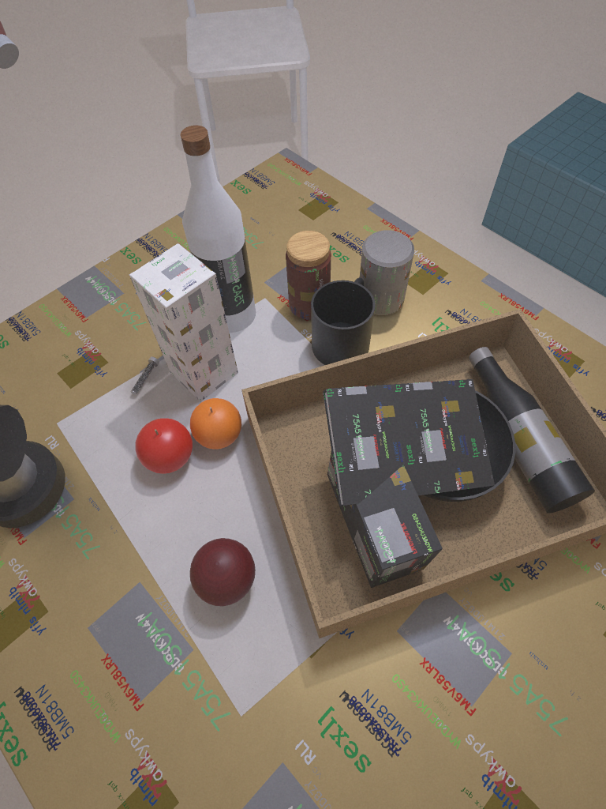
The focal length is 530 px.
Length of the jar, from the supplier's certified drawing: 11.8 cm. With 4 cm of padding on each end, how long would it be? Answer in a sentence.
Going by the figure you gave, it's 19.8 cm.

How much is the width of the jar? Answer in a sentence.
The jar measures 5.4 cm across.

